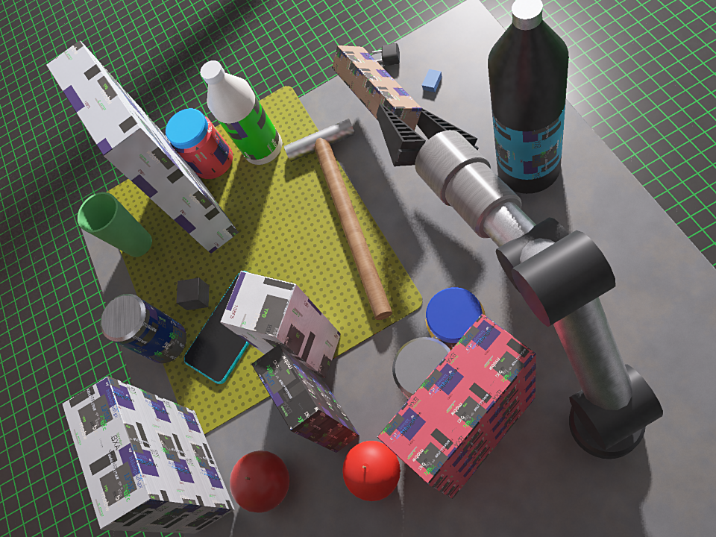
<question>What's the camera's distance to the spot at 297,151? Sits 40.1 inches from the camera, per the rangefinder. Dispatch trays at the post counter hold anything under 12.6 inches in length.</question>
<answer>The camera is 40.1 inches from the spot at 297,151.</answer>
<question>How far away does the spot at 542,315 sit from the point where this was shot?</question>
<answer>The camera is 23.5 inches from the spot at 542,315.</answer>
